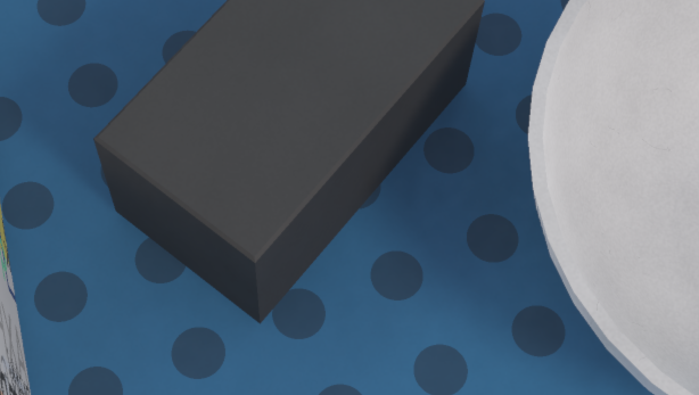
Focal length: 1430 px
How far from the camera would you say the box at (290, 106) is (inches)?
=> 12
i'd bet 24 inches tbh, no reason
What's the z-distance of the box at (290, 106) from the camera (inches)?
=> 12
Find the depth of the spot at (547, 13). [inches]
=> 14
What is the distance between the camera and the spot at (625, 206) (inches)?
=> 13
